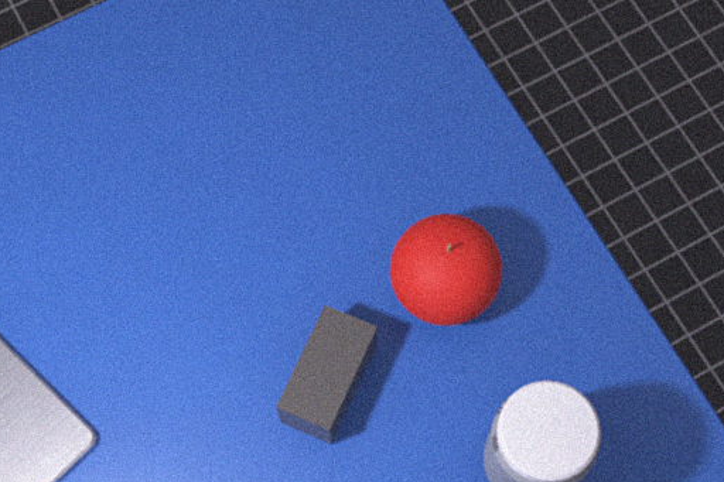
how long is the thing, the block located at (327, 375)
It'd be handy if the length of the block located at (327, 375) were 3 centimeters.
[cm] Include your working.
Depth ≈ 87.0 cm
Endpoints: (301, 430), (353, 317)
Span in pixels = √((353 - 301)² + (430 - 317)²) = 124 px
Focal length ≈ 1290 px
Real span = depth · span in pixels / focal length = 87.0 · 124 / 1290 = 8.4 cm
